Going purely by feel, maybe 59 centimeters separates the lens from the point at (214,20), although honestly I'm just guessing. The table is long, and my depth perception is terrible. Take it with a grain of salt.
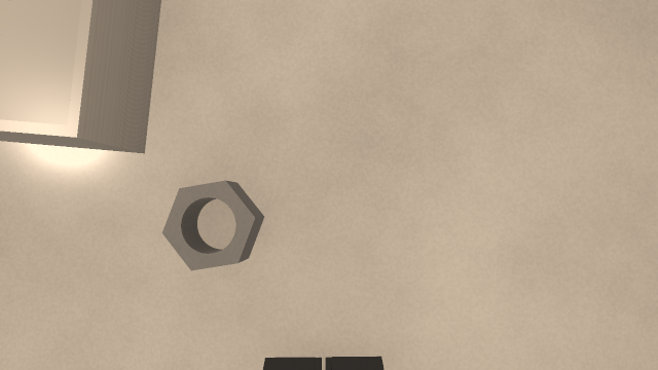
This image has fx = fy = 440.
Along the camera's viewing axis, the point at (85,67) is 9 centimeters out.
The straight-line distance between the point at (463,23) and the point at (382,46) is 2 centimeters.
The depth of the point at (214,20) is 11 centimeters.
